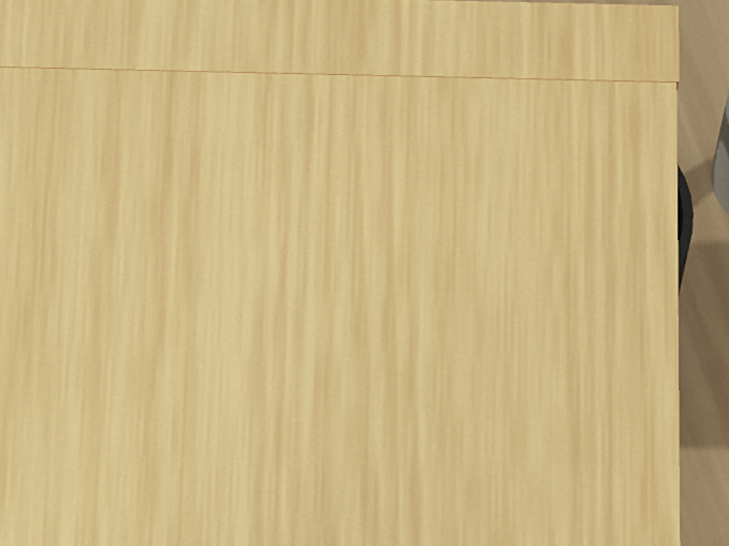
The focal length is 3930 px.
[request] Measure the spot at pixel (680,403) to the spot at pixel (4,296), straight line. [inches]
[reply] 18.7 inches
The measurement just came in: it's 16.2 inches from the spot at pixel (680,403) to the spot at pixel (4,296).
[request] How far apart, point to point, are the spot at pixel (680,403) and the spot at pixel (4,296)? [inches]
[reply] 16.2 inches
